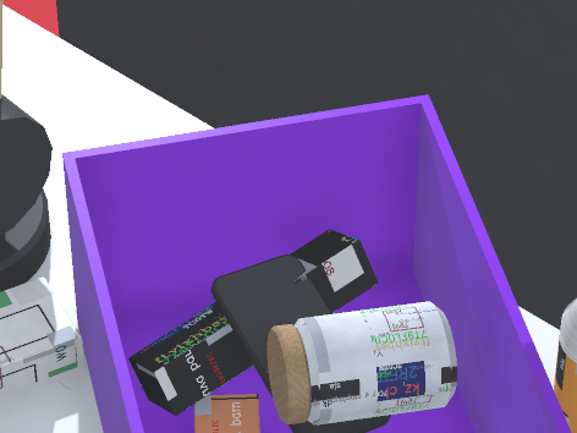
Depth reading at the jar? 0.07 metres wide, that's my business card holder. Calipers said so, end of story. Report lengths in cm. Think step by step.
True span ≈ 6.9 cm
Edges: (354, 310), (369, 416)
Apparent span = √((369 − 354)² + (416 − 310)²) = 107 px
Focal length ≈ 2400 px
Distance = focal length × true span ÷ apparent span = 2400 × 6.9 ÷ 107 = 154.8 cm
